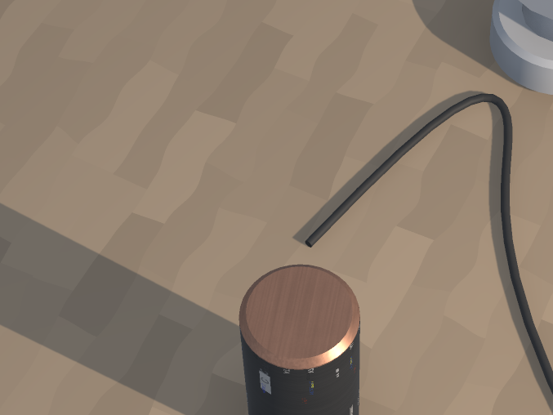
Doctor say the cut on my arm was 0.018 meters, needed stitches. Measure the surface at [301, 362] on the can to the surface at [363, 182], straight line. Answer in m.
0.232
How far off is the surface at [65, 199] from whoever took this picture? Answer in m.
1.133
